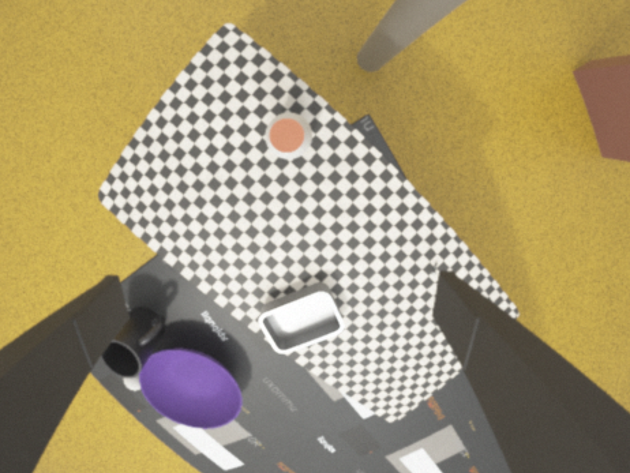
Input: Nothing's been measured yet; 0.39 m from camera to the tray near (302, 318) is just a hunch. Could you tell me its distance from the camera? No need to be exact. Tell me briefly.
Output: The tray near (302, 318) is at a depth of 0.49 m.
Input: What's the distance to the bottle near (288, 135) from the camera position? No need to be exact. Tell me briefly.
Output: The depth at the bottle near (288, 135) is 0.28 m.
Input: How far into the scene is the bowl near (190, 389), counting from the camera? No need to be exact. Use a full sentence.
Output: The camera is separated from the bowl near (190, 389) by 0.52 m.
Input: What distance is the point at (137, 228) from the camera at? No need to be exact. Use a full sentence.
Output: The distance from the camera to the point at (137, 228) is 0.44 m.
